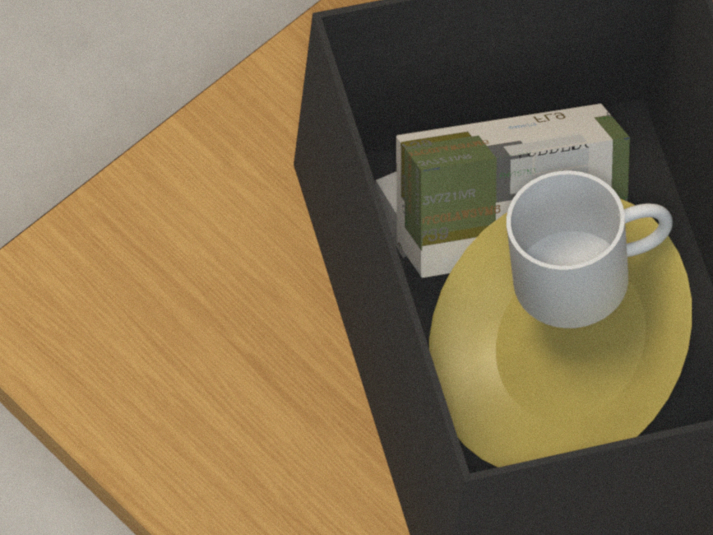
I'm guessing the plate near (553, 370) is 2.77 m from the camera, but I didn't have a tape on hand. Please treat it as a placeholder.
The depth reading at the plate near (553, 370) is 2.74 m.
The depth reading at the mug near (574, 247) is 2.73 m.
